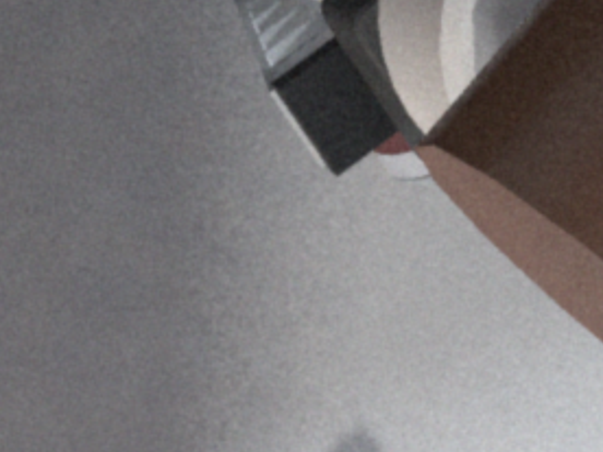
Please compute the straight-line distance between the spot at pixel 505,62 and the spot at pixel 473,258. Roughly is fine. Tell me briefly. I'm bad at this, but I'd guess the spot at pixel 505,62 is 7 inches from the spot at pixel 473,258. From the spot at pixel 505,62 to the spot at pixel 473,258 it is 16 inches.
